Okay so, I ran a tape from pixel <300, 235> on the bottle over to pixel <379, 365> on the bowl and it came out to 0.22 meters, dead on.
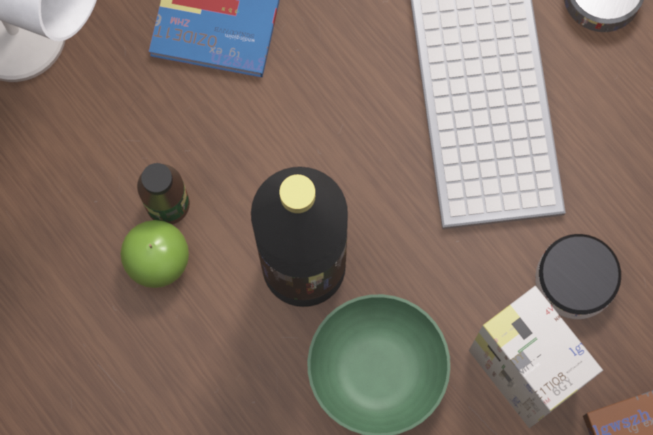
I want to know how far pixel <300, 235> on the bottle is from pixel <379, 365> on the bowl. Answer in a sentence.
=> The stated value is 0.22 meters.
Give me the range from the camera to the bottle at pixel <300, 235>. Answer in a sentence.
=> That's 1.07 meters.
